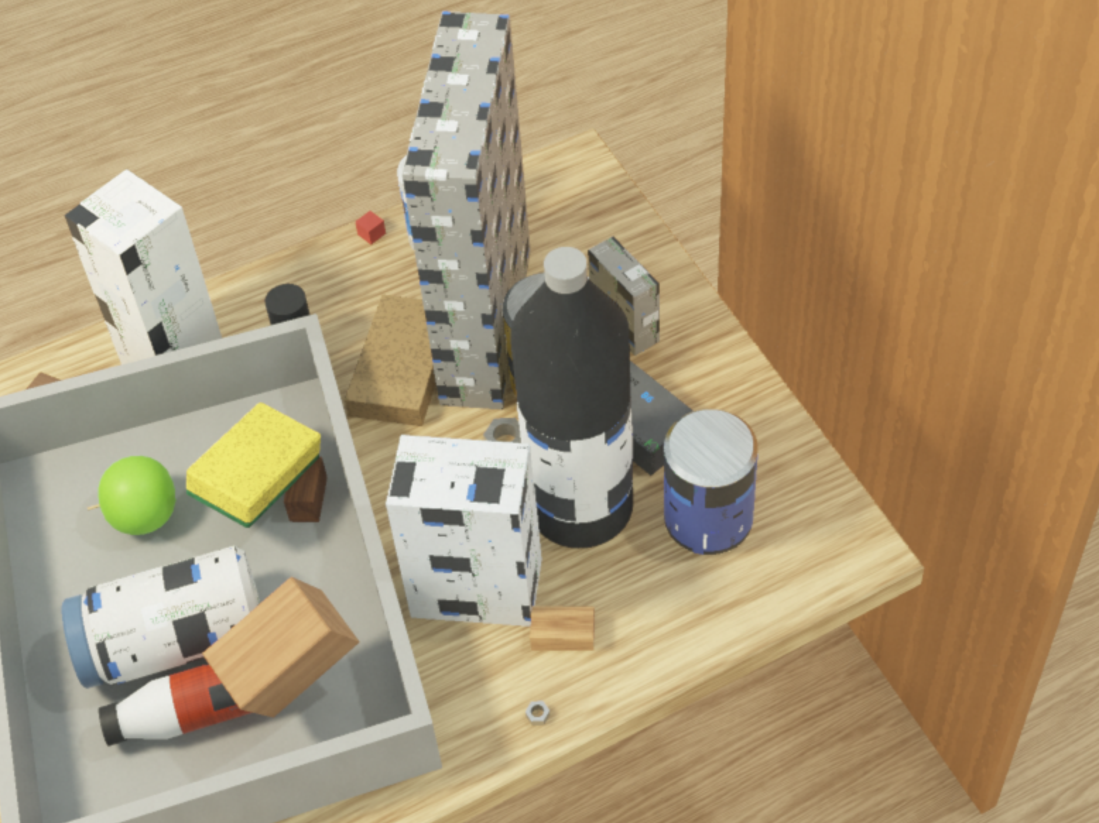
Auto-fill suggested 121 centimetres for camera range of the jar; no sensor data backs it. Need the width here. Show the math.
Depth ≈ 133.5 cm
Endpoints: (148, 570), (175, 665)
Size in the image = √((175 - 148)² + (665 - 570)²) = 99 px
Focal length ≈ 1760 px
Actual size = depth · size in the image / focal length = 133.5 · 99 / 1760 = 7.5 cm
